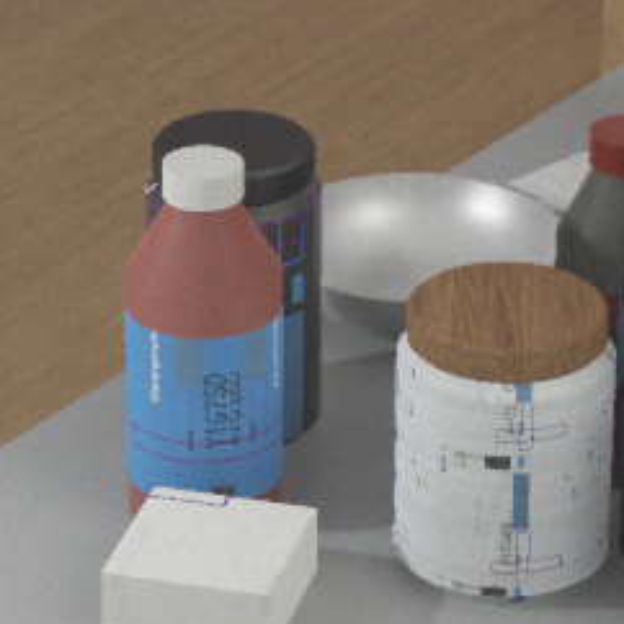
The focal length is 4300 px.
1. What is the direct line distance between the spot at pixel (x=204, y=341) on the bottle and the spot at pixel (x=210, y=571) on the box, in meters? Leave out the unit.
0.09
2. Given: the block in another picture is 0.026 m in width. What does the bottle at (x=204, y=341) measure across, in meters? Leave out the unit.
0.06
